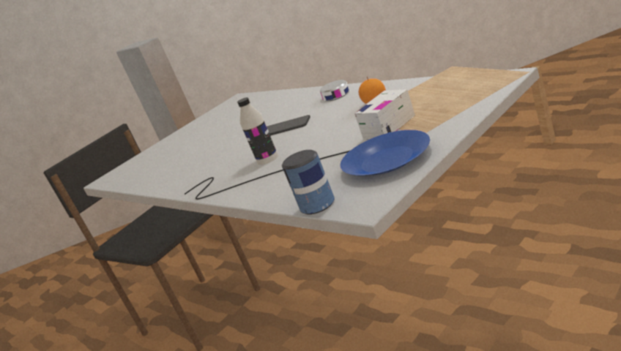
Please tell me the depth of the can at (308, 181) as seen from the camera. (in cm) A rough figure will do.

117 cm

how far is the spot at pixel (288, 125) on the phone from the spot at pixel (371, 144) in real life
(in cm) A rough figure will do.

42 cm

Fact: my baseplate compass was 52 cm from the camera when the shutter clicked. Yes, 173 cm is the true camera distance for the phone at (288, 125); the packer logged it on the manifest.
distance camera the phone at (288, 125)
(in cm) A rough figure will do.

173 cm

